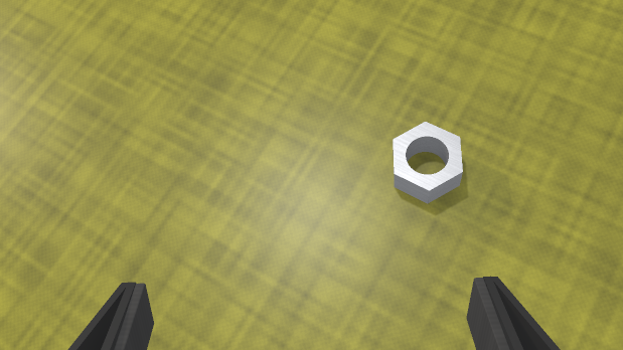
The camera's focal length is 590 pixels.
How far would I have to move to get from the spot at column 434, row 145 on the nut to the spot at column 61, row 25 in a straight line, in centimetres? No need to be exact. around 25 centimetres
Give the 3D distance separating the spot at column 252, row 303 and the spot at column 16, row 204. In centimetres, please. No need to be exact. around 15 centimetres
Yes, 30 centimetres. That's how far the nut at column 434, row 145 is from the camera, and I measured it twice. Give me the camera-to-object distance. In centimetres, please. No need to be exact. 30 centimetres
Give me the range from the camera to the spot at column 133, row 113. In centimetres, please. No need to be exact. around 34 centimetres
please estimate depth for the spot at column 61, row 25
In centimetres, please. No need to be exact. around 38 centimetres
